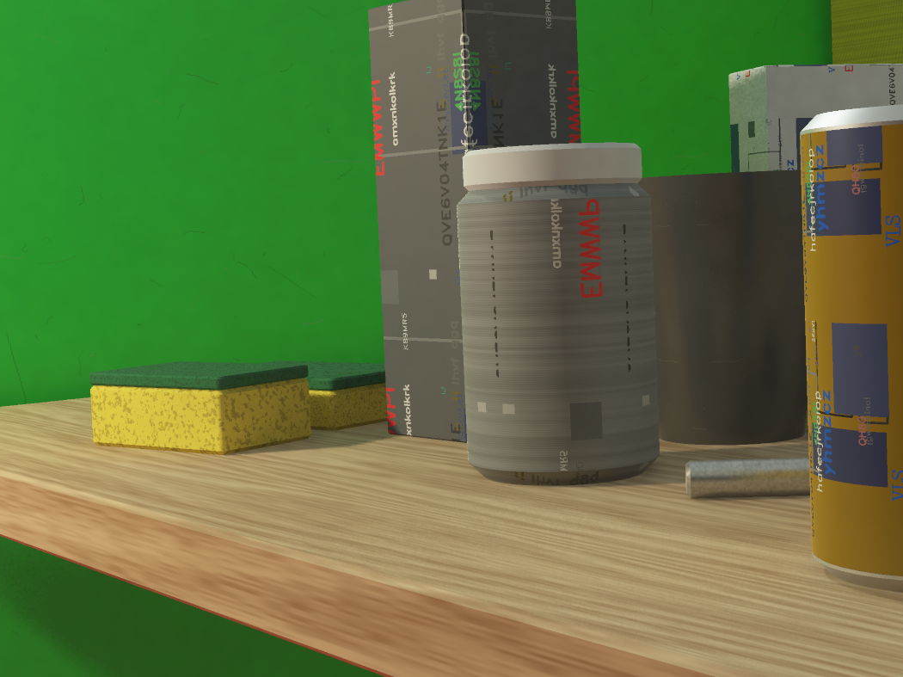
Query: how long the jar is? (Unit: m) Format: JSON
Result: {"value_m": 0.124}
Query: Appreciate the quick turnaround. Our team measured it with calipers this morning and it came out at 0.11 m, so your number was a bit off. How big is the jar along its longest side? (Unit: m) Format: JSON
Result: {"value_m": 0.11}
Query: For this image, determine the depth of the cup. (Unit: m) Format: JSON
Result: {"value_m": 0.58}
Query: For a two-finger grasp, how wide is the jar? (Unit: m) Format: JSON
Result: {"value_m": 0.064}
